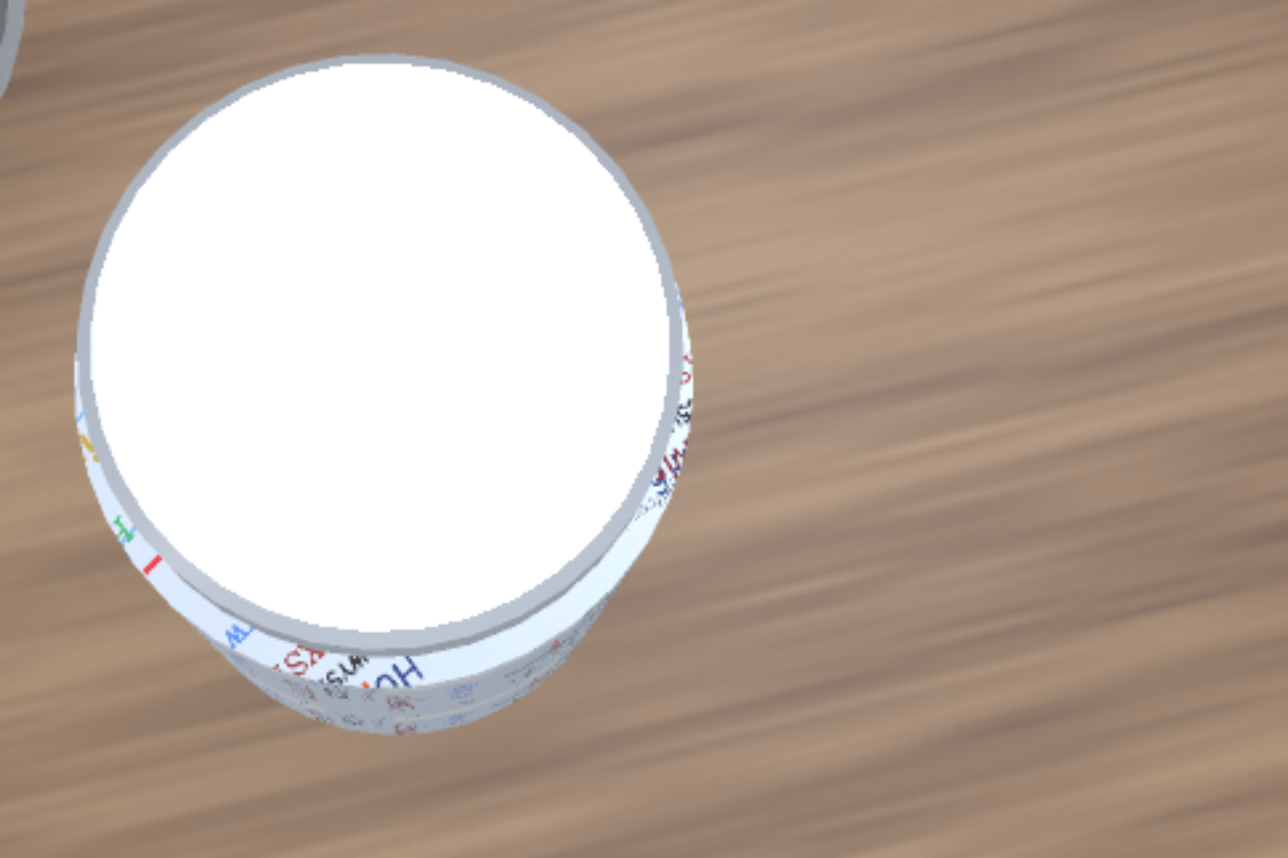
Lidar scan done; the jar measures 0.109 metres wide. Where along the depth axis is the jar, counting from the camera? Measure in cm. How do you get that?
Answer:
Real size = 10.9 cm (your figure)
Opposite edges: (129, 189), (630, 565)
Size in the image = √((630 − 129)² + (565 − 189)²) = 626 px
Focal length ≈ 2210 px
Distance = focal length × real size / size in the image = 2210 × 10.9 / 626 = 38.5 cm
